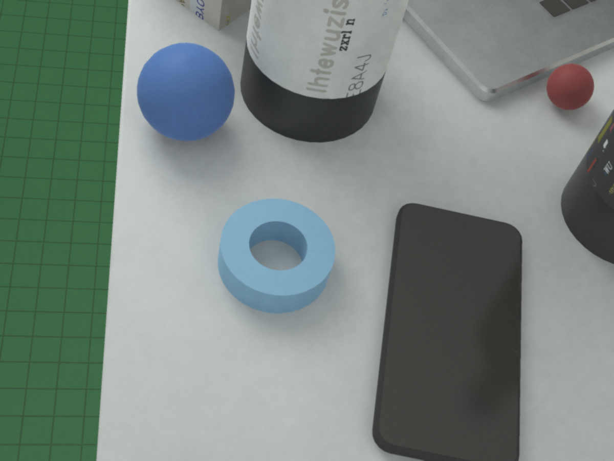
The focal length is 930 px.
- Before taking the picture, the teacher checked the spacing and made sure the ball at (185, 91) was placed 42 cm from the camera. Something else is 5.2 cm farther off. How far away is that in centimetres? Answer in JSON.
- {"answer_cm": 47.2}
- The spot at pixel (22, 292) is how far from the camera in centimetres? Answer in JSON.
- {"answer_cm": 114.8}
